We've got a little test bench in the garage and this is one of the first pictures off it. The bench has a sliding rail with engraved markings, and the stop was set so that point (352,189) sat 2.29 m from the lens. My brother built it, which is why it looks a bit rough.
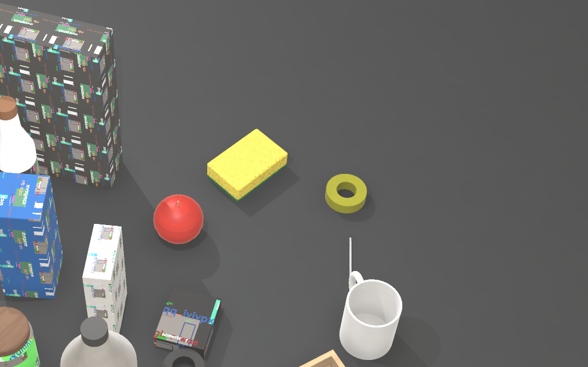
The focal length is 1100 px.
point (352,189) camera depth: 2.29 m.
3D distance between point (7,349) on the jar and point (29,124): 0.49 m.
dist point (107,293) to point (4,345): 0.19 m.
